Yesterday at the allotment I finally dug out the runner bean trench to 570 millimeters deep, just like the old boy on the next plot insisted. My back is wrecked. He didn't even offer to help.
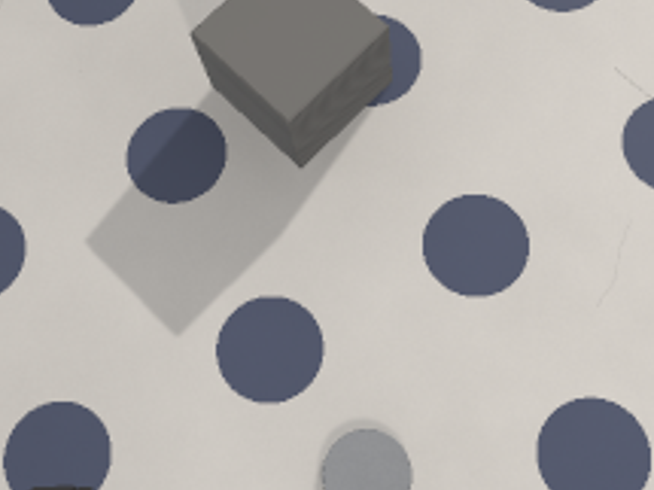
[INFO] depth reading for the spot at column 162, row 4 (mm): 278
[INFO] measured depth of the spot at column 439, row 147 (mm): 263
